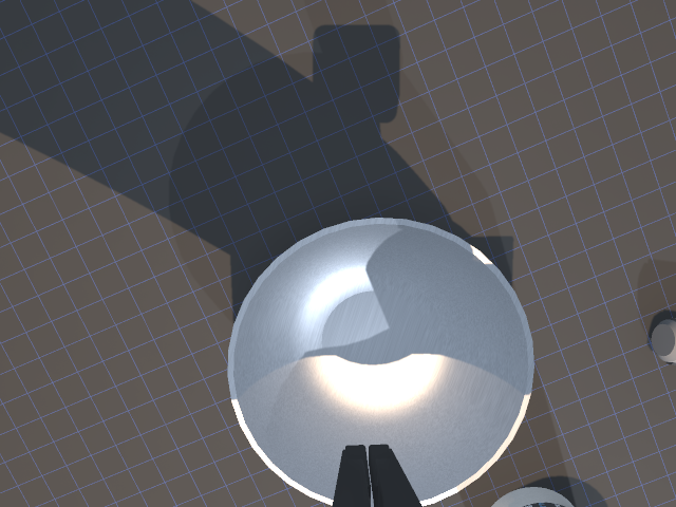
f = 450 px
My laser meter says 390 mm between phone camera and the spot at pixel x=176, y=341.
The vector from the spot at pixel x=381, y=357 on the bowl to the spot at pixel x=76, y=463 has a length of 288 mm.
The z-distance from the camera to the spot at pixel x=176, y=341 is 390 mm.
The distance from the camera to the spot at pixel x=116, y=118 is 367 mm.
